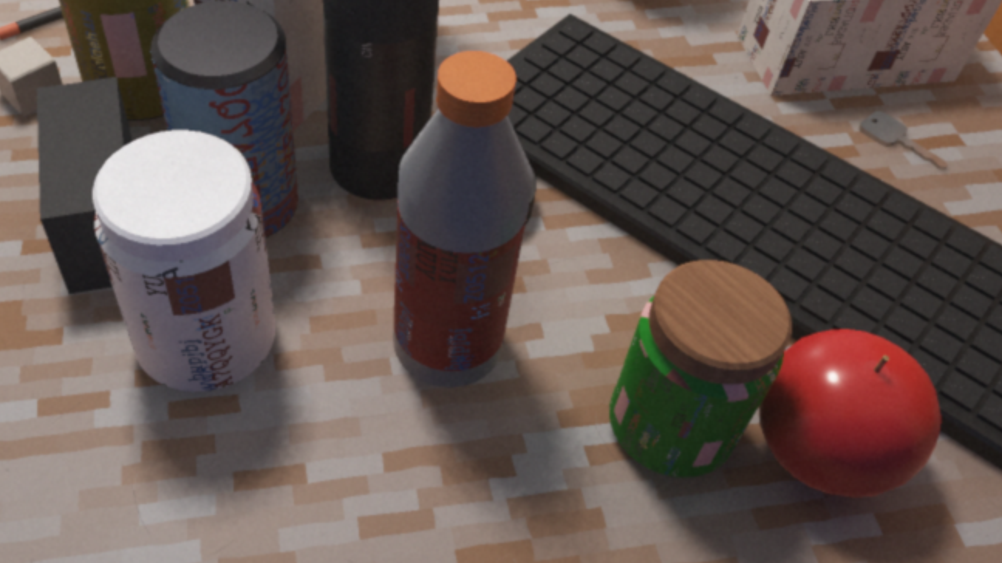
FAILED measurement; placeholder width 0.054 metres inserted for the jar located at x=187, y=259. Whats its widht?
approximately 0.069 metres
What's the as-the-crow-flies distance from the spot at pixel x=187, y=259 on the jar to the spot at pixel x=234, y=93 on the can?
approximately 0.096 metres
